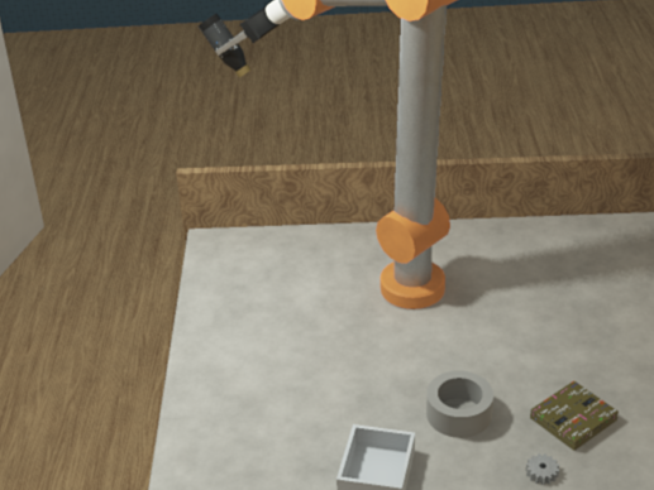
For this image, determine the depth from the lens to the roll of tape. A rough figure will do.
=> 186 centimetres
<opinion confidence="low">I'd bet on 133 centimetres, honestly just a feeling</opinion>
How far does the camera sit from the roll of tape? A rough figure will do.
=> 186 centimetres
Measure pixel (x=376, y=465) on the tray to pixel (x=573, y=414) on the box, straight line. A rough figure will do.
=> 34 centimetres
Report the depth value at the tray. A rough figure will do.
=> 183 centimetres
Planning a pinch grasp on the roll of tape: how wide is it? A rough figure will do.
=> 11 centimetres
